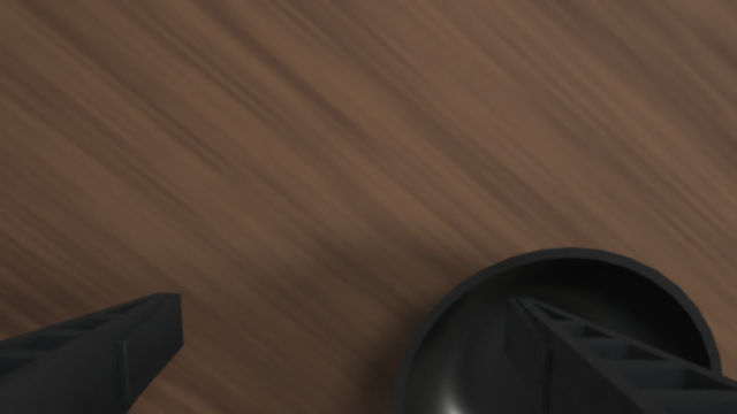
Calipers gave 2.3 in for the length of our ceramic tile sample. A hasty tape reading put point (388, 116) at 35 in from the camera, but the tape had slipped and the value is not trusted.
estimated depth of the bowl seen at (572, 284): 6.3 in
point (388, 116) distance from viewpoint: 6.2 in
